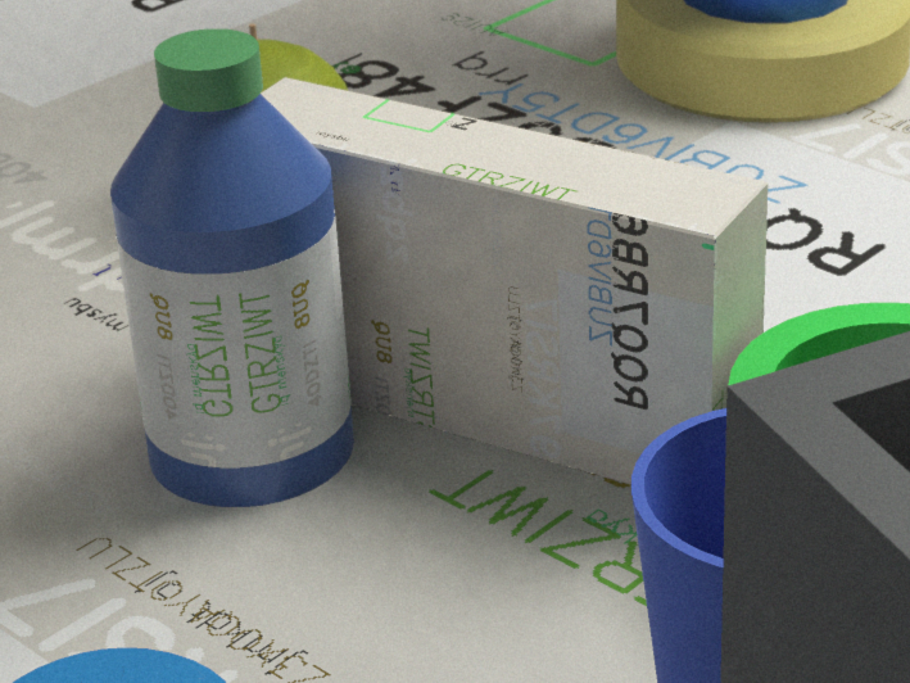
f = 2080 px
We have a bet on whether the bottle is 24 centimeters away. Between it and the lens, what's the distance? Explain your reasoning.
Actual size ~ 6.4 cm
Edges: (122, 279), (338, 255)
Size in pixels = sqrt((338 - 122)**2 + (279 - 255)**2) = 217 px
Distance from the camera = focal length * actual size / size in pixels = 2080 * 6.4 / 217 = 61.3 cm
